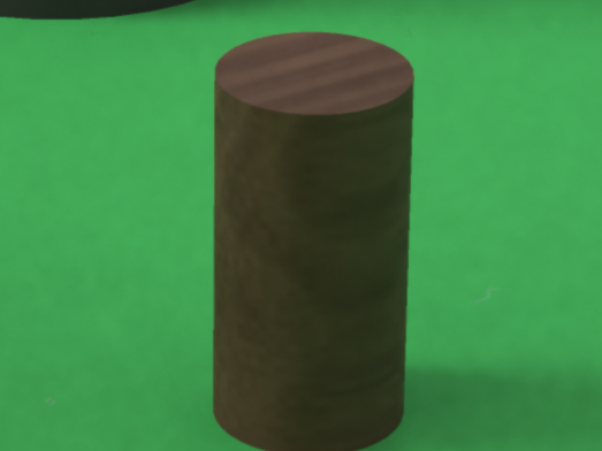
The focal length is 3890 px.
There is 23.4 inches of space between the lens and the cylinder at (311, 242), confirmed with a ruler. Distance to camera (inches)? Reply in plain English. The scene depth at the cylinder at (311, 242) is 23.4 inches.
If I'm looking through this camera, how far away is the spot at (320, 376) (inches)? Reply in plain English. Measured from the camera, the spot at (320, 376) is 23.8 inches away.
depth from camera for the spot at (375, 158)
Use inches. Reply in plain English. The scene depth at the spot at (375, 158) is 23.3 inches.
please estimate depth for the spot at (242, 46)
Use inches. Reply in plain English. The distance from the camera to the spot at (242, 46) is 23.9 inches.
